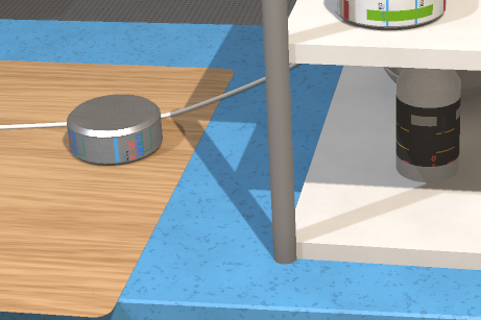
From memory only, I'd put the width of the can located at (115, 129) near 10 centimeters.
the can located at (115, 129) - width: 8.4 centimeters.
